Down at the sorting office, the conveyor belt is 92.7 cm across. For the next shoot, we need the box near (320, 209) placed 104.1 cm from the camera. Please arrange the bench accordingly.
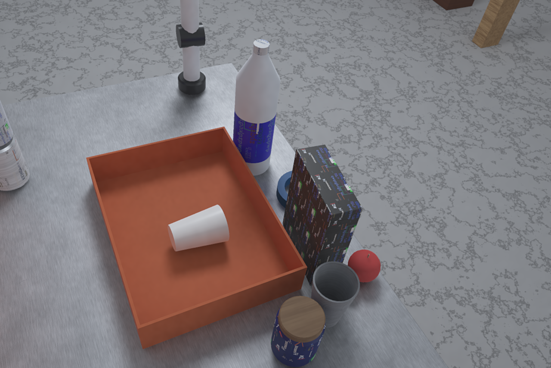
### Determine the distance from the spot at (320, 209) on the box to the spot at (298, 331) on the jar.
about 19.7 cm

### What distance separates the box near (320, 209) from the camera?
about 79.5 cm

